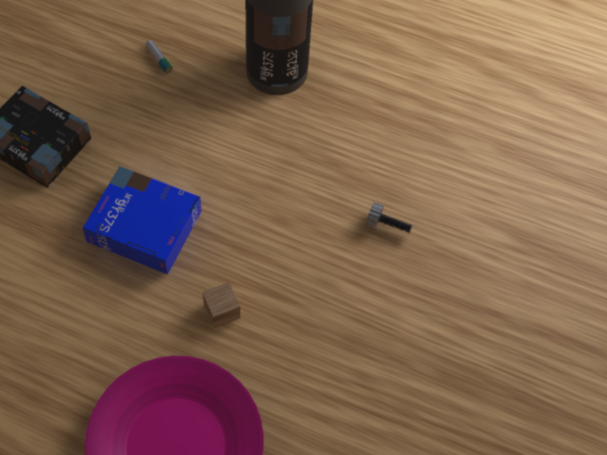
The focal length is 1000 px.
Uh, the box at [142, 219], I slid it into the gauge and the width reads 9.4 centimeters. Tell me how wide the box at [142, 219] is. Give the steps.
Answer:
True size: about 9.4 cm, as given
There's nothing to calculate: the width is 9.4 cm.
